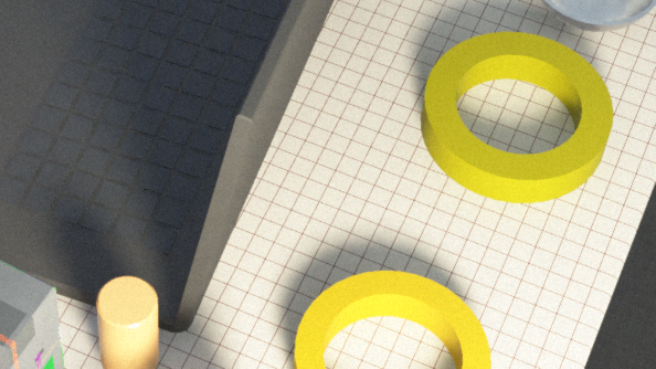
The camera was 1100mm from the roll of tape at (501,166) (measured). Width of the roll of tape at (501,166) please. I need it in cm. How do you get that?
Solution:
Distance from the camera ≈ 110.0 cm (your figure)
Opposite edges: (423, 102), (610, 133)
Apparent span = √((610 - 423)² + (133 - 102)²) = 190 px
Focal length ≈ 1750 px
True span = distance from the camera · apparent span / focal length = 110.0 · 190 / 1750 = 11.9 cm
